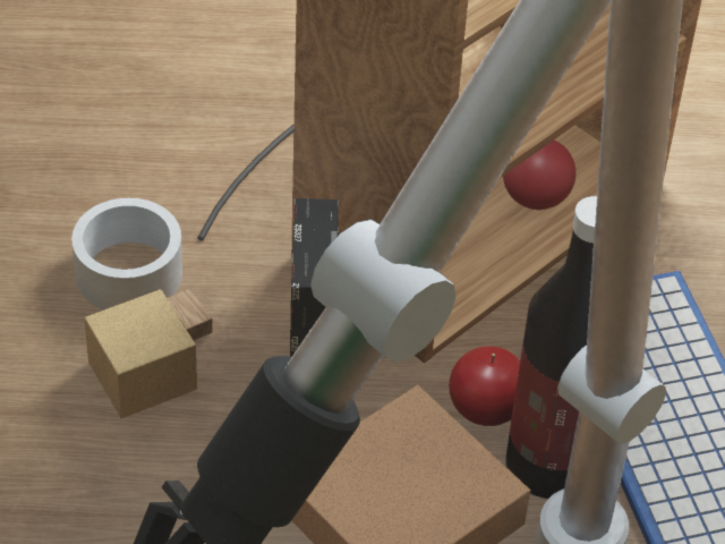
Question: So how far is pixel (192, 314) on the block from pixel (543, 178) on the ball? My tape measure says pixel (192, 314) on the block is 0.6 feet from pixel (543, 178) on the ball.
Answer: 0.6 feet

